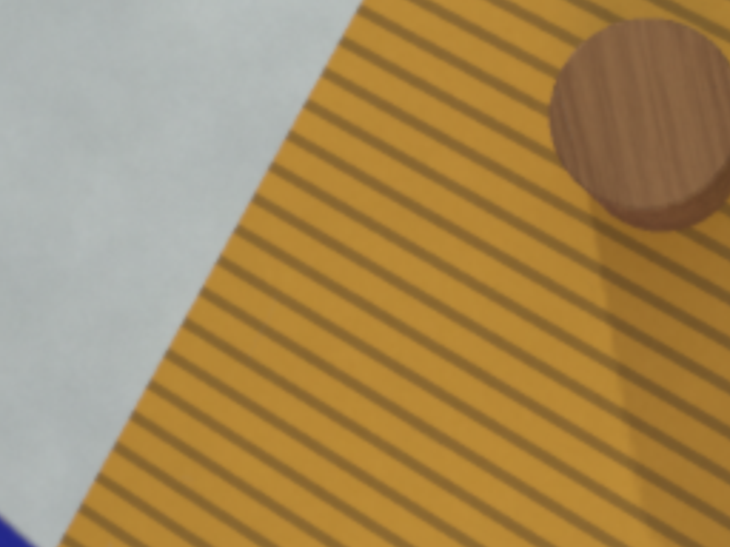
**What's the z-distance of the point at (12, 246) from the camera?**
~12.9 inches.

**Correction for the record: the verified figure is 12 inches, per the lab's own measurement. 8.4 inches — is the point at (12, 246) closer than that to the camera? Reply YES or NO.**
NO.

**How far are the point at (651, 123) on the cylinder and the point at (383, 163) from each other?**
~3.1 inches.

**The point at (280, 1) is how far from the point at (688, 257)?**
~4.3 inches.

